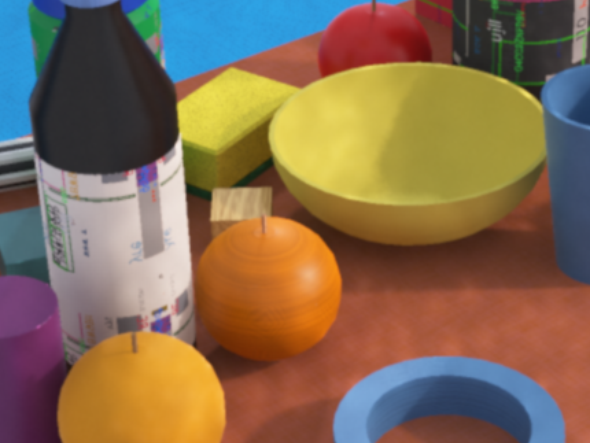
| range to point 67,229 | 35.1 inches |
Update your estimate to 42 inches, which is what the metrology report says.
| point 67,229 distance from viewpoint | 42 inches |
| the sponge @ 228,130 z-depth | 51.3 inches |
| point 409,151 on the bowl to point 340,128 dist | 2 inches |
